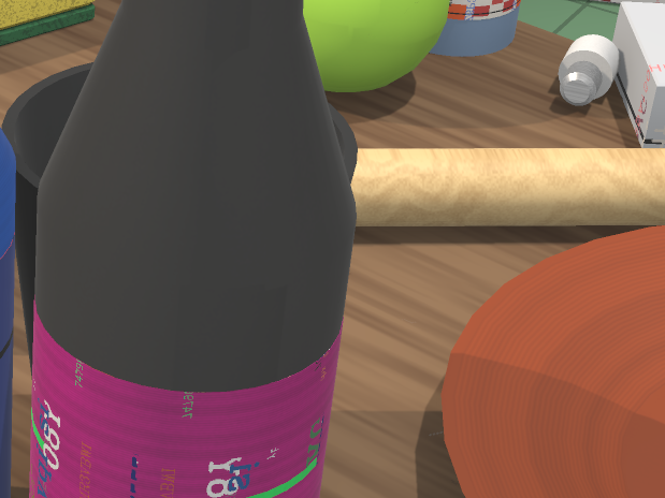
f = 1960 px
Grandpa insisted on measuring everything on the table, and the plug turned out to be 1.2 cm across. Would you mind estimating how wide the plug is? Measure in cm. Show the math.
True size ≈ 1.2 cm (given)
No estimate is needed, so the answer is 1.2 cm.
